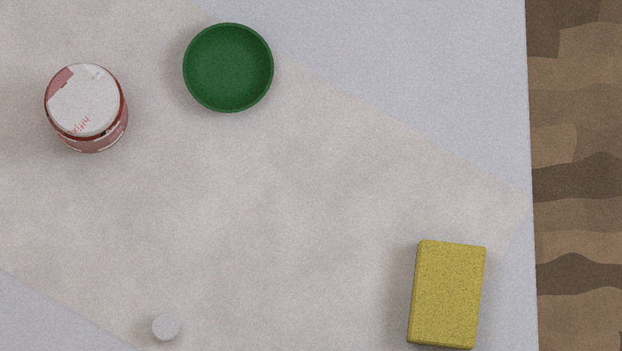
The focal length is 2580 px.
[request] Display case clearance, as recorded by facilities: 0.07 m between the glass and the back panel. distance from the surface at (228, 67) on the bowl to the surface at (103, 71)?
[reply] 0.16 m
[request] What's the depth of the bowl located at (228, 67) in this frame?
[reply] 2.37 m
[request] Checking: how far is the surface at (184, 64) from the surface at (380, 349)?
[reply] 0.31 m
